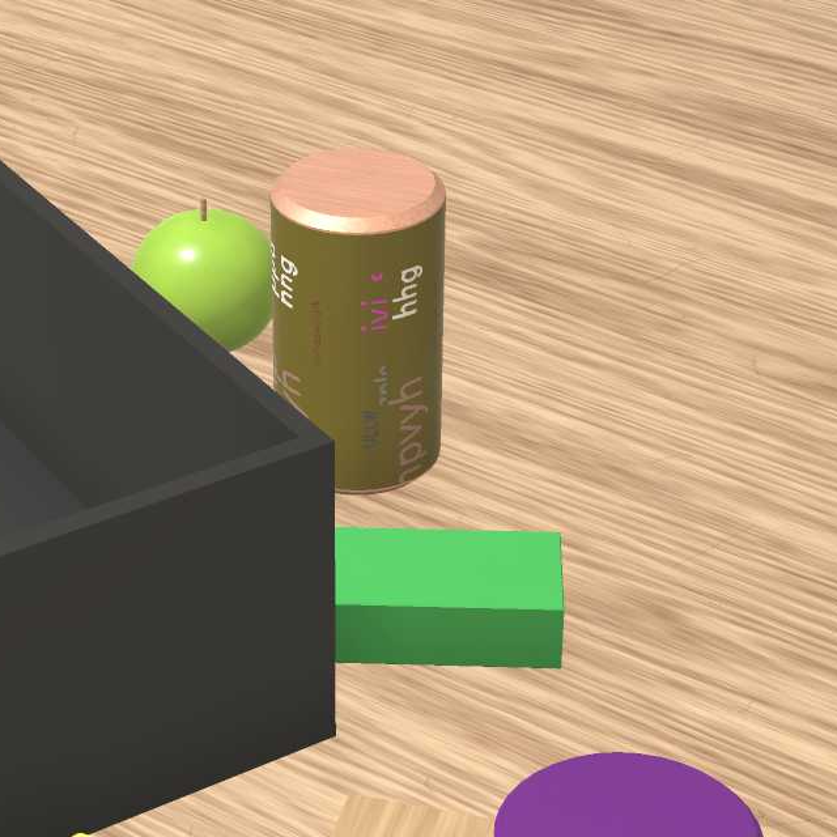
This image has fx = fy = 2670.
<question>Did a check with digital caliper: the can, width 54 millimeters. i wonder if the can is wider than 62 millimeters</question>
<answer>No</answer>
